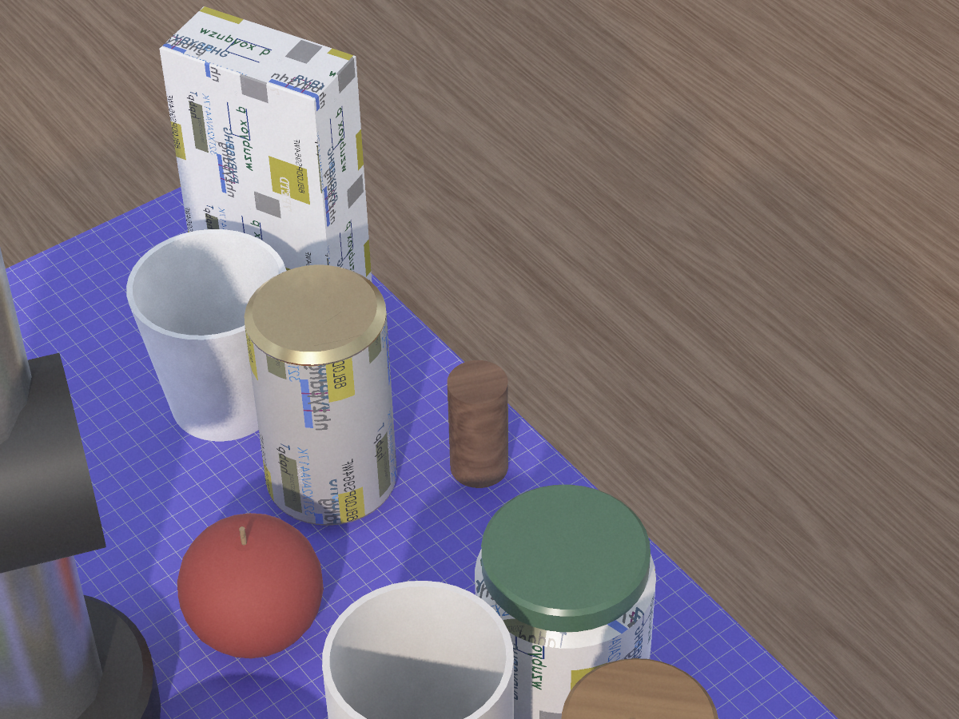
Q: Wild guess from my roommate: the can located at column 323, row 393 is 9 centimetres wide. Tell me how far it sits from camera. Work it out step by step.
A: Real size: about 6.4 cm
Endpoints: (255, 399), (391, 390)
Apparent size = sqrt((391 - 255)^2 + (399 - 390)^2) = 136 px
Focal length: about 2070 px
Distance from the camera = focal length * real size / apparent size = 2070 * 6.4 / 136 = 97.4 cm
